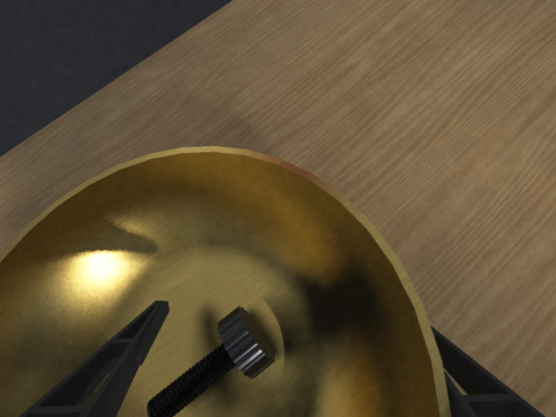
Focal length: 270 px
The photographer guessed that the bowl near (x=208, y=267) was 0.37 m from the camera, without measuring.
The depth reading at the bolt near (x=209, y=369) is 0.12 m.
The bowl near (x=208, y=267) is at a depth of 0.15 m.
